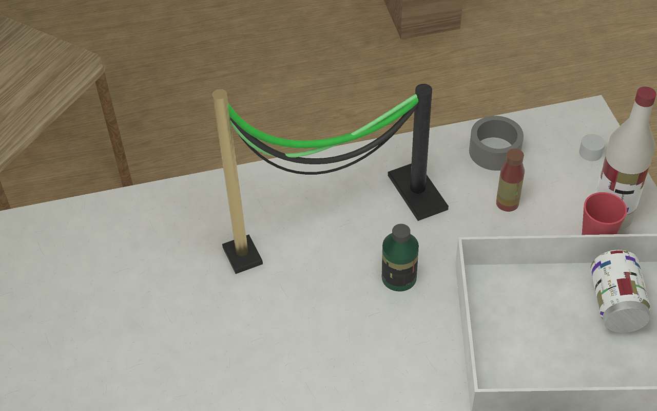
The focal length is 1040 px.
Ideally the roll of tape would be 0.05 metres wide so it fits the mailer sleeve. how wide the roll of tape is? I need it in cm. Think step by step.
Distance ≈ 194.7 cm
Opposite edges: (470, 138), (521, 147)
Span in pixels = √((521 - 470)² + (147 - 138)²) = 52 px
True span = distance × span in pixels / focal length = 194.7 × 52 / 1040 = 9.7 cm
